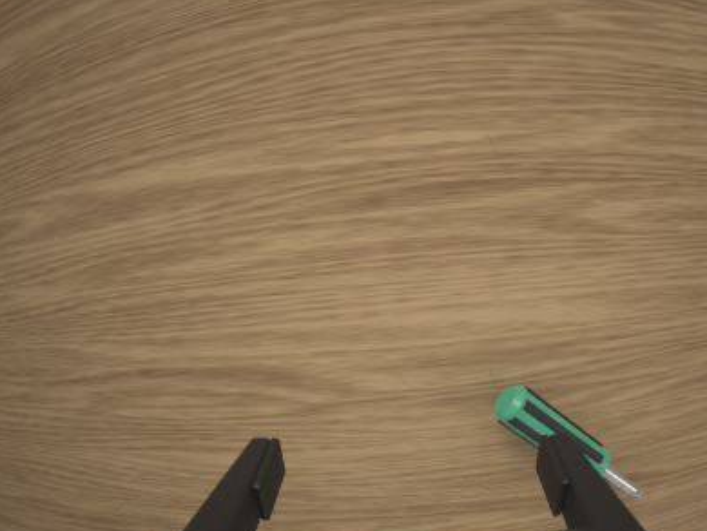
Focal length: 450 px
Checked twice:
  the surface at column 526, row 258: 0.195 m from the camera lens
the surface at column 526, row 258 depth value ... 0.195 m
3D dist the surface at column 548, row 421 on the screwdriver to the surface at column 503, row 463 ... 0.047 m
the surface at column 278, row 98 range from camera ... 0.19 m
